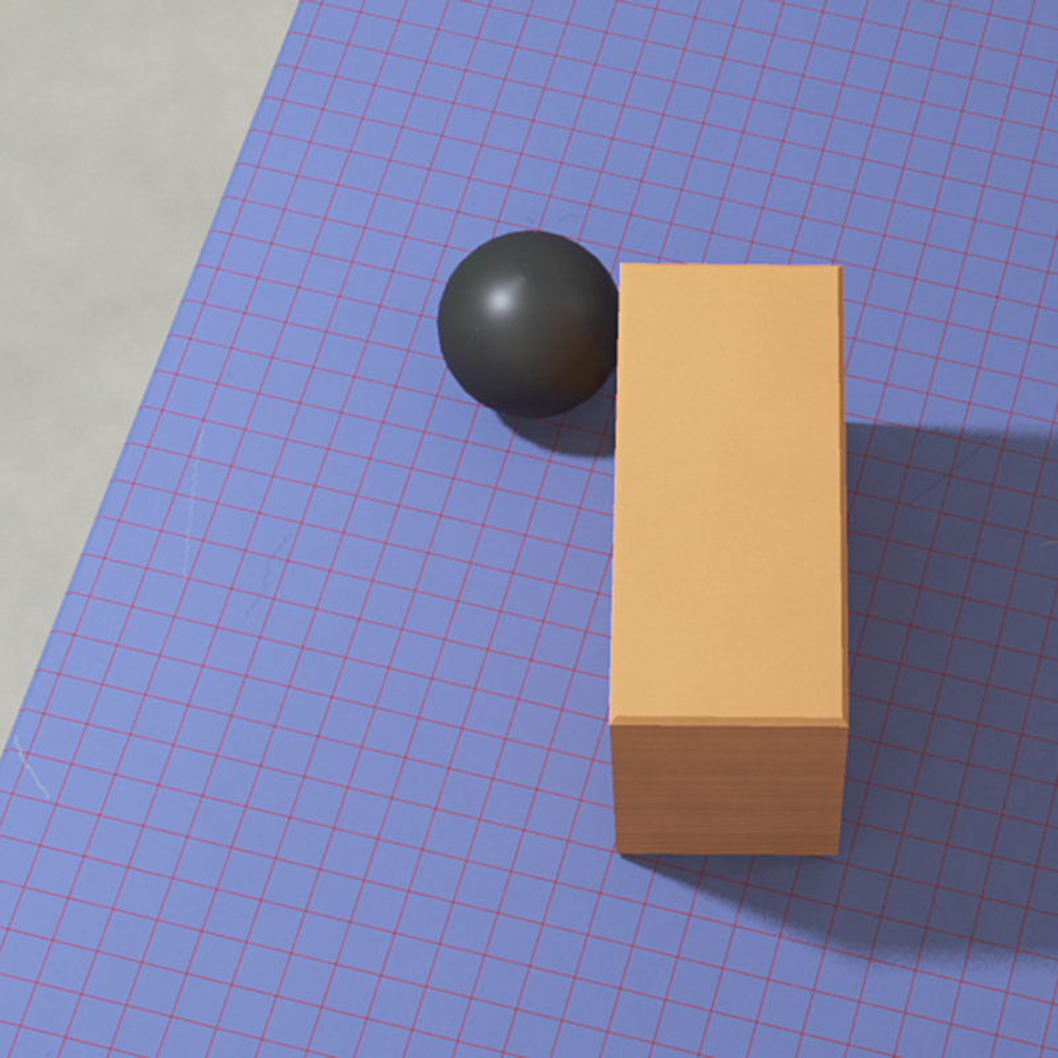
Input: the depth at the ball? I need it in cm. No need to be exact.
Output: 81
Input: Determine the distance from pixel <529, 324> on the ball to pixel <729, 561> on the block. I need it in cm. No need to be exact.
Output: 9
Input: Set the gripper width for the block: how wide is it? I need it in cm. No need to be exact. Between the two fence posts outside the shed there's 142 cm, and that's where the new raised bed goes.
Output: 5
